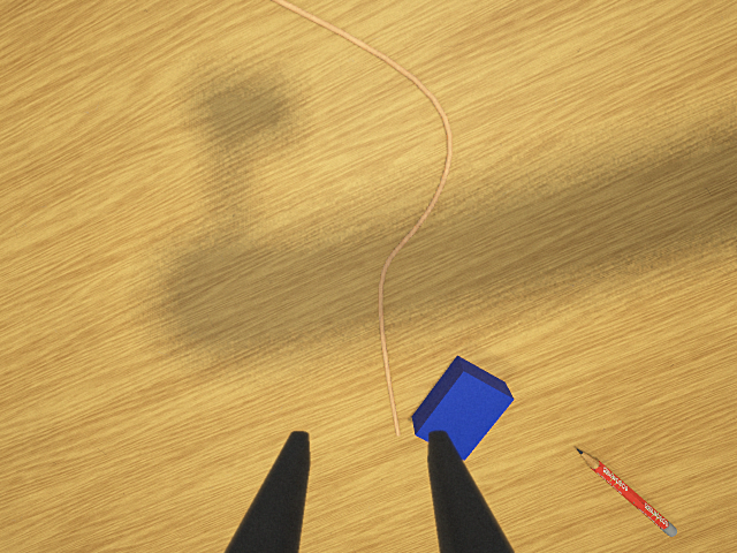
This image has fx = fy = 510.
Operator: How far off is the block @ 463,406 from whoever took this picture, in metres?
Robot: 0.339 m.
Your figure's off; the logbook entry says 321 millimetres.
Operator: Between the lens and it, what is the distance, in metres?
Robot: 0.321 m.
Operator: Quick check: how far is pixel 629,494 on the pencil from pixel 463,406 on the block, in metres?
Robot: 0.154 m.
